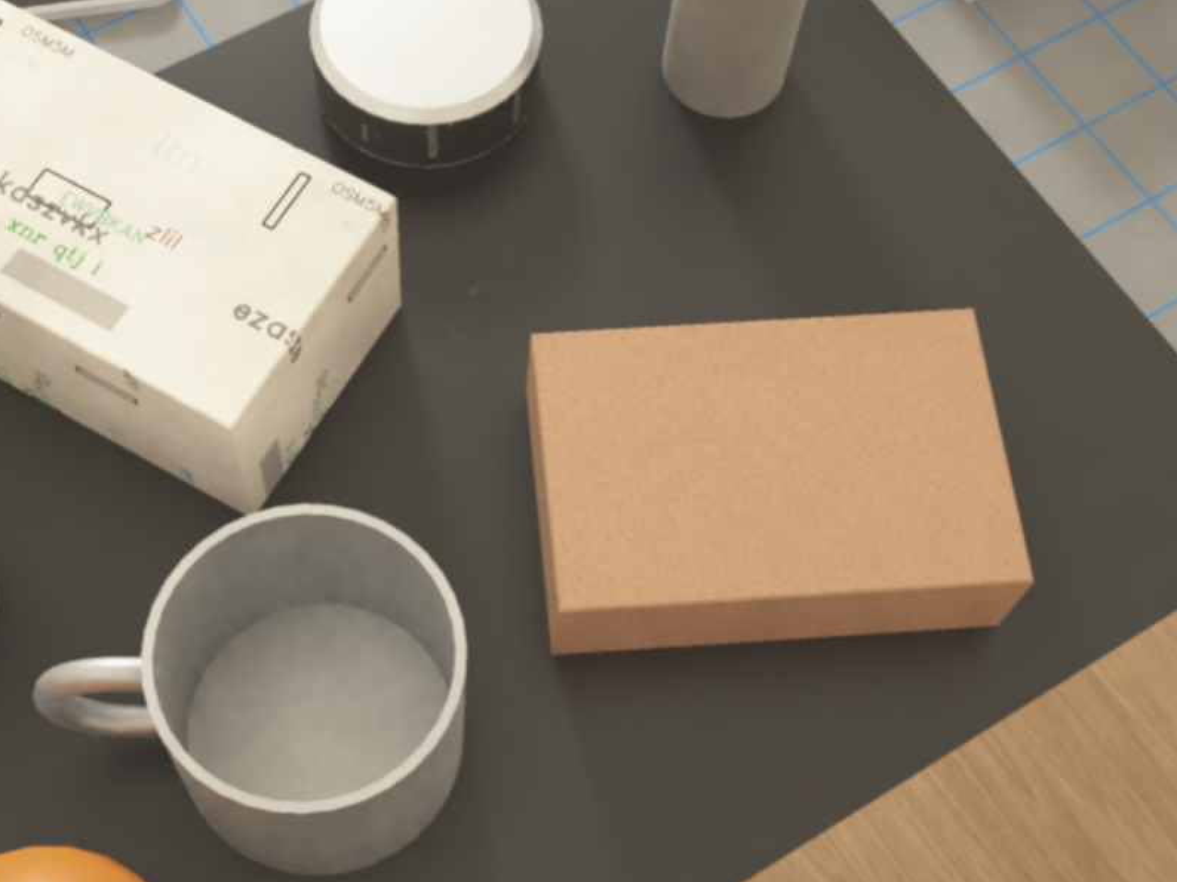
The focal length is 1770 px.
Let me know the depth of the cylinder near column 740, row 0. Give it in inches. 24 inches
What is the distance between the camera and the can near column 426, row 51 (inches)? 25.1 inches
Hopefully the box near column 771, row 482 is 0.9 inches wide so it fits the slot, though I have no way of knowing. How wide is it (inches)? 4.1 inches
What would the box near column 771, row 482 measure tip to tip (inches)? 5.9 inches
